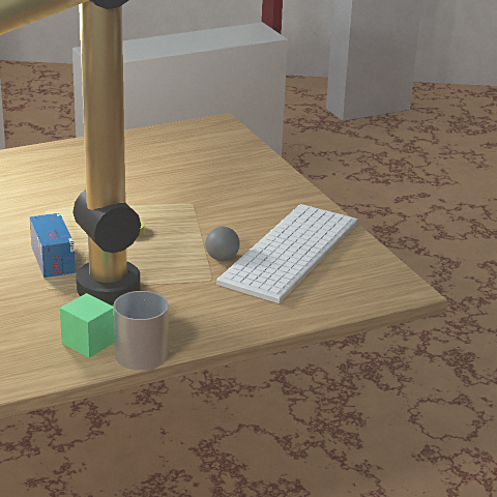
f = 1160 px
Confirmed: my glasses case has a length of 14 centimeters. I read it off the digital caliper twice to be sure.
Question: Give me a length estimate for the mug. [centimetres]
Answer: I'd say 13 centimeters.

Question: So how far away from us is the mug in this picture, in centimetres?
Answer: It's 188 centimeters away.

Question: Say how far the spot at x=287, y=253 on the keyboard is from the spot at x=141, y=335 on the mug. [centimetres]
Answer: Roughly 46 centimeters.

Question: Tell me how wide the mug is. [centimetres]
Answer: Close to 9 centimeters.

